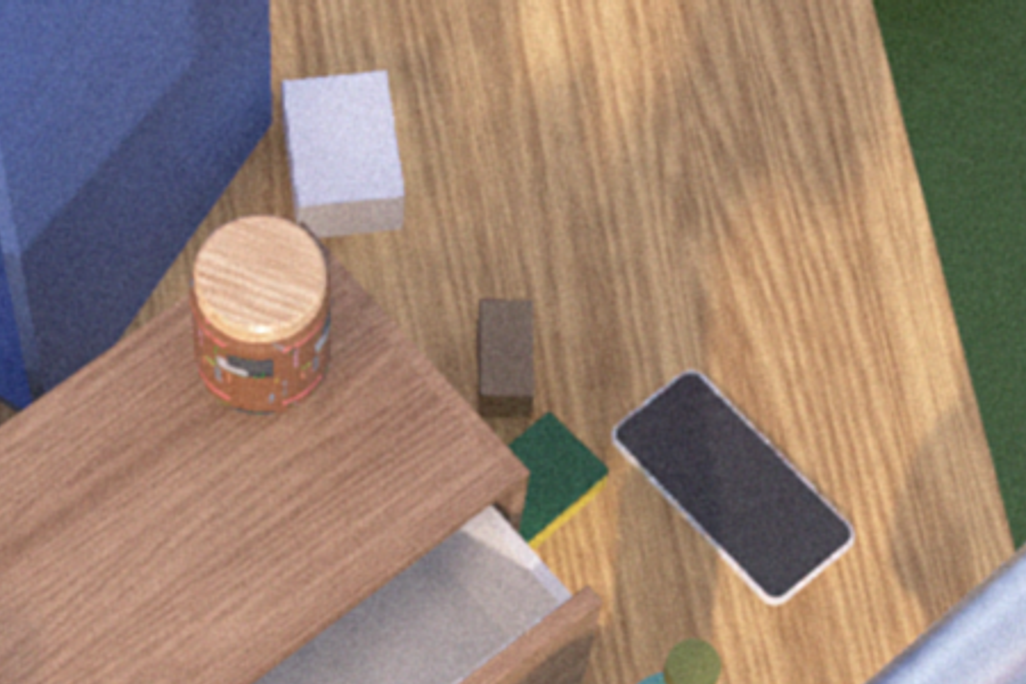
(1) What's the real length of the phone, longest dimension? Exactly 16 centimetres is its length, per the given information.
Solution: 16 centimetres
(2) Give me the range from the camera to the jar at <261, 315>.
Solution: 158 centimetres
